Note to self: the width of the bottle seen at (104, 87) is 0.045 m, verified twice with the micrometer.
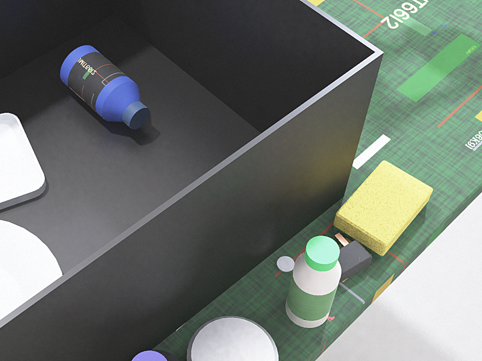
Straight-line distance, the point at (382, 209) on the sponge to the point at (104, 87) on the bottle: 0.277 m.
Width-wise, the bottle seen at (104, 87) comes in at 0.045 m.
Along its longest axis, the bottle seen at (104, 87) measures 0.101 m.
